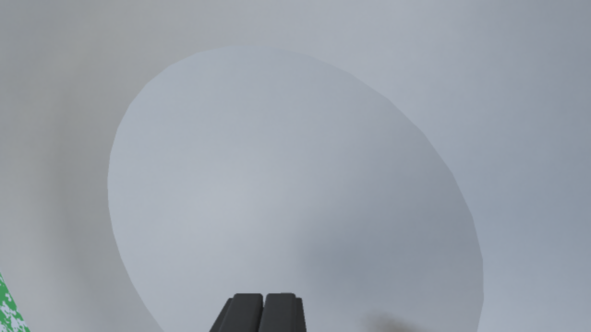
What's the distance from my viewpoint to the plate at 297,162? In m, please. I'd estimate 0.098 meters.
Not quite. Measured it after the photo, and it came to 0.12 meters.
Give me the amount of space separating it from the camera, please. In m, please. 0.12 meters, going by the figure you gave.
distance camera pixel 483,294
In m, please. It's 0.107 meters away.
